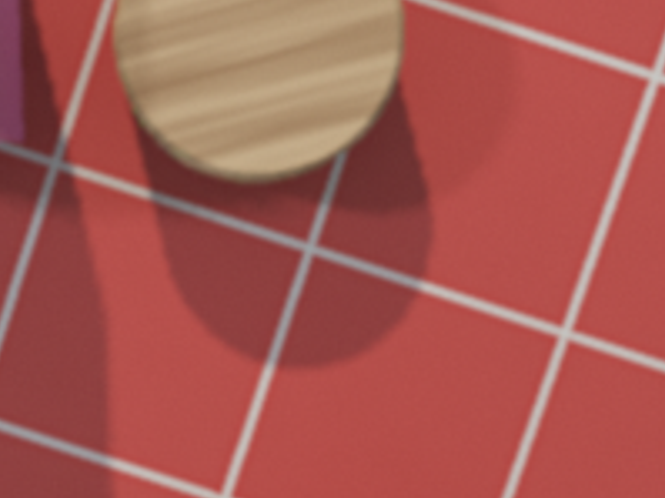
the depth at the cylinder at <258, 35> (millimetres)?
228
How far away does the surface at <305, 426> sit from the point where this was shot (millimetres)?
252
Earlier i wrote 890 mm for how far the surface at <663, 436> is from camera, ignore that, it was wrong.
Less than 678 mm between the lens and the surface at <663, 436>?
Yes
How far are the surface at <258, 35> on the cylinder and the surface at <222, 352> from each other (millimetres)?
63
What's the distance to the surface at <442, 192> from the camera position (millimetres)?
254
